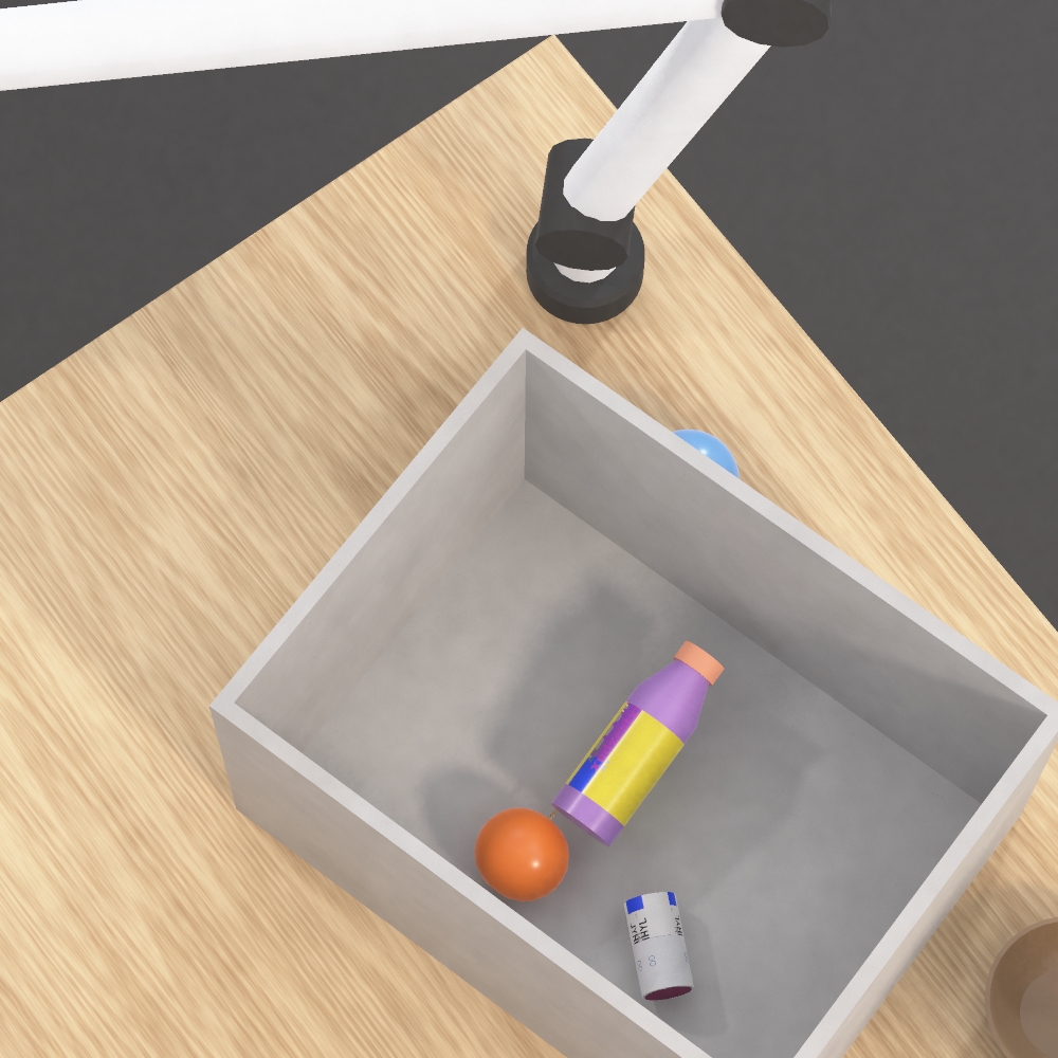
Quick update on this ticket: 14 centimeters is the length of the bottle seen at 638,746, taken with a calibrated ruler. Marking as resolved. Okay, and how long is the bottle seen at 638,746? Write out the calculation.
Actual size = 14.0 cm (your figure)
There's nothing to calculate: the length is 14.0 cm.
